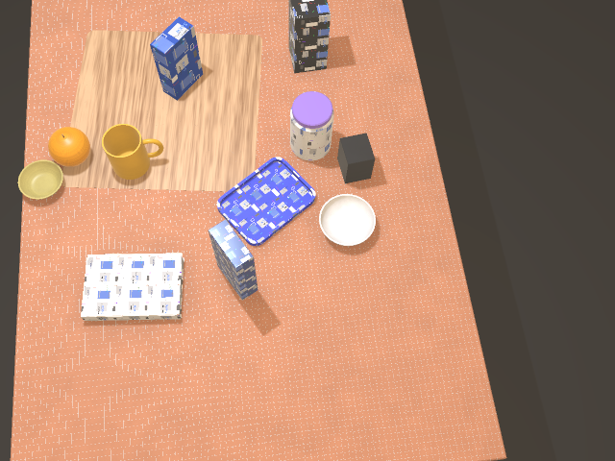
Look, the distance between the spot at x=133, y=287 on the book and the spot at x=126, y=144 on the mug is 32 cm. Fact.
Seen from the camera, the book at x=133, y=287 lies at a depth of 129.5 cm.
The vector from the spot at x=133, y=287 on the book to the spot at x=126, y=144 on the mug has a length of 32 cm.
